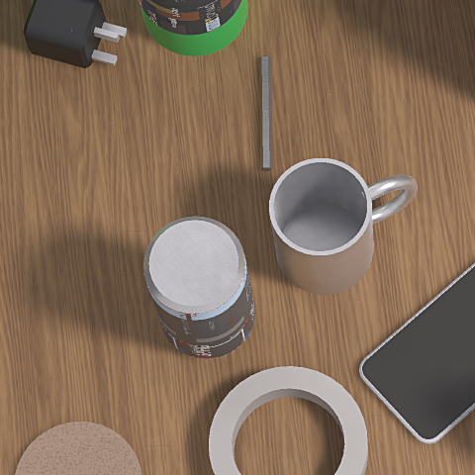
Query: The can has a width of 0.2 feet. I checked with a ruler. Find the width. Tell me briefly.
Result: The physical width of the can comes out to 0.2 feet.
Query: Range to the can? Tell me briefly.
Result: Measured from the camera, the can is 5.1 feet away.
